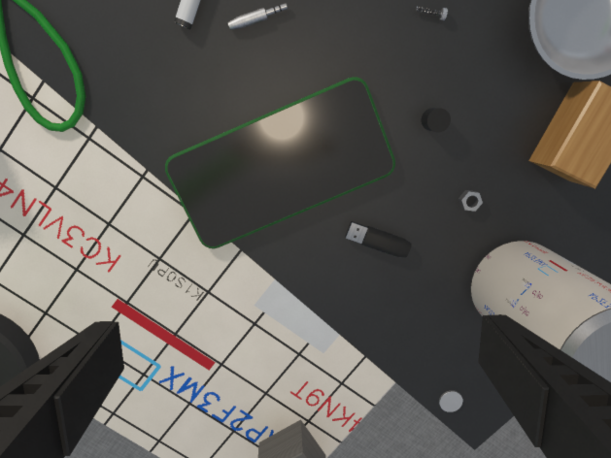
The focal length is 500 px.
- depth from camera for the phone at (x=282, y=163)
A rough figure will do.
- Measured from the camera, the phone at (x=282, y=163) is 32 centimetres away.
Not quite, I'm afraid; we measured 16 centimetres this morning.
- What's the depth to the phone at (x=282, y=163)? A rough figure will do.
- In camera coordinates, the phone at (x=282, y=163) has a depth of 16 centimetres.
